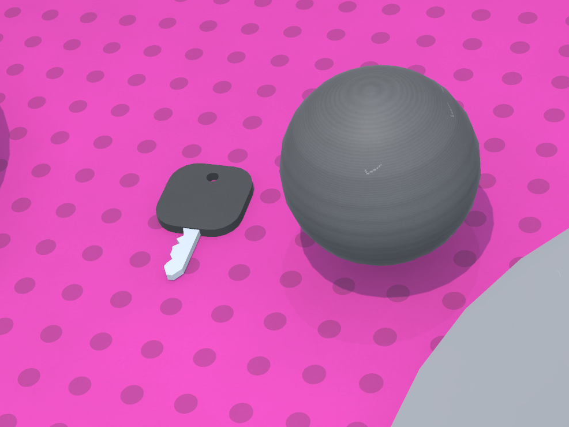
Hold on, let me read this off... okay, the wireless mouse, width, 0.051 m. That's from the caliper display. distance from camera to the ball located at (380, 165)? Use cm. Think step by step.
Real size: about 5.5 cm
Edges: (280, 165), (479, 165)
Size in the image = 479 - 280 = 199 px
Focal length: about 1310 px
Distance from the camera = focal length * real size / size in the image = 1310 * 5.5 / 199 = 36.2 cm
